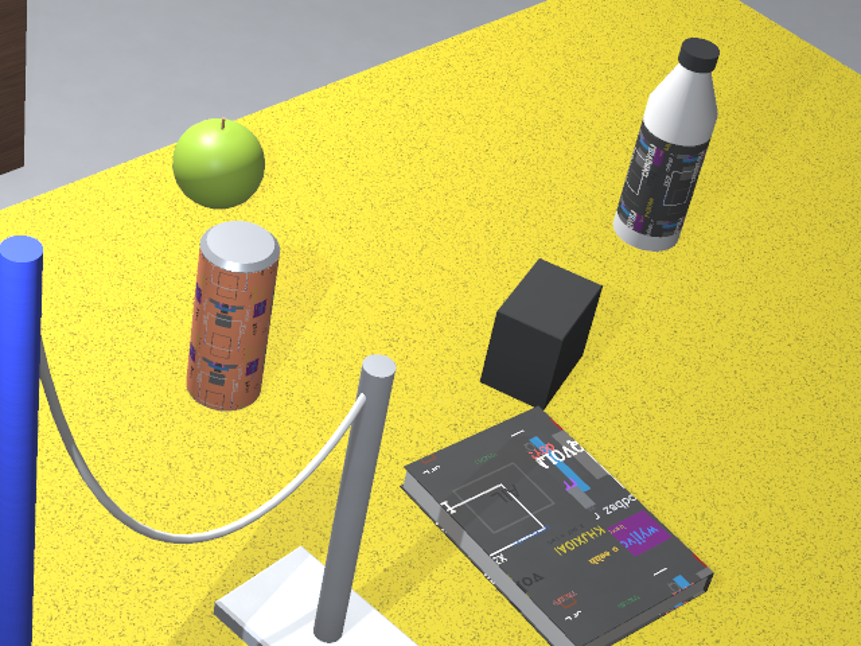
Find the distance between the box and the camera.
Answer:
Approx. 50.3 inches
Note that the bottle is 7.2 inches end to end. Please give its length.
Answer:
7.2 inches
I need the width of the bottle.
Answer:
Approx. 2.1 inches
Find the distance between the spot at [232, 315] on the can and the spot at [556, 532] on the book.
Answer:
Approx. 10.2 inches
